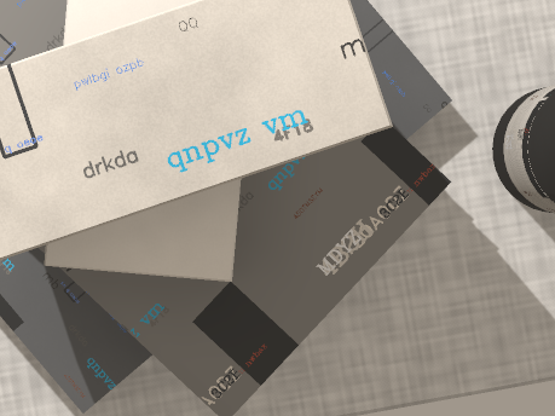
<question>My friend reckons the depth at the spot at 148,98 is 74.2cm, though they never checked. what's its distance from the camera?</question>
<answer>65.9cm.</answer>
